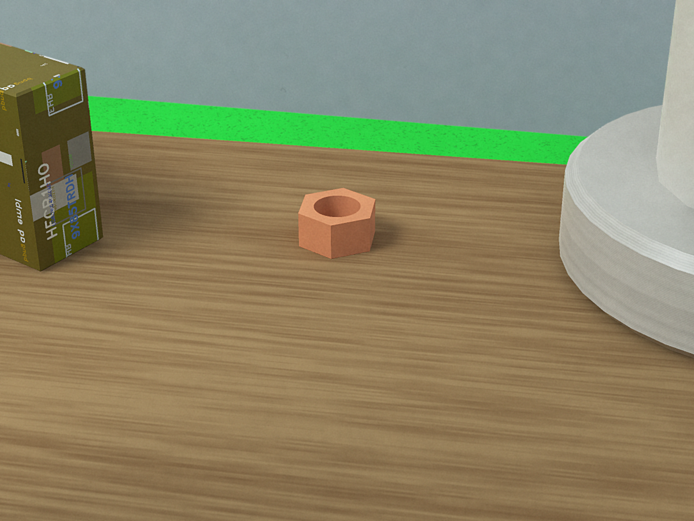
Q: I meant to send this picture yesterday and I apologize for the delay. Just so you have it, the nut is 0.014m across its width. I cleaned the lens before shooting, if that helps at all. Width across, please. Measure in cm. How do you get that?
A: Real size ≈ 1.4 cm (as stated)
Answer: 1.4 cm
